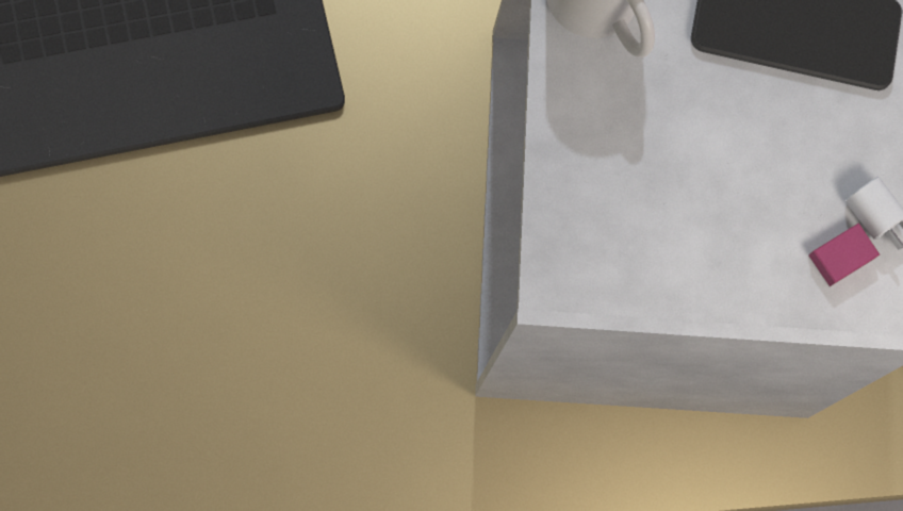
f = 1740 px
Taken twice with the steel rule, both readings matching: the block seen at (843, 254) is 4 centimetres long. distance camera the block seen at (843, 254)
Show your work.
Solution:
Actual span ≈ 4.0 cm (your figure)
Endpoints: (819, 270), (869, 238)
Span in the image = √((869 − 819)² + (270 − 238)²) = 59 px
Distance from the camera = focal length × actual span ÷ span in the image = 1740 × 4.0 ÷ 59 = 118.0 cm
